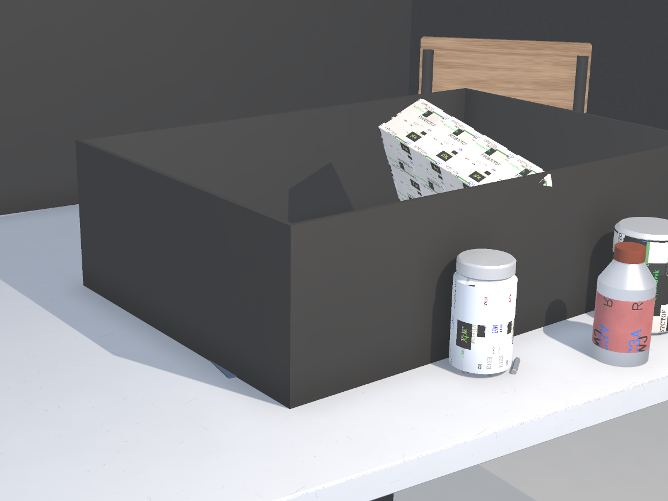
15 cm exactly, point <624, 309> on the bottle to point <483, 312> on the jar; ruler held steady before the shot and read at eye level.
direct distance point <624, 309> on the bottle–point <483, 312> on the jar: 15 cm
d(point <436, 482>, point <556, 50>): 114 cm
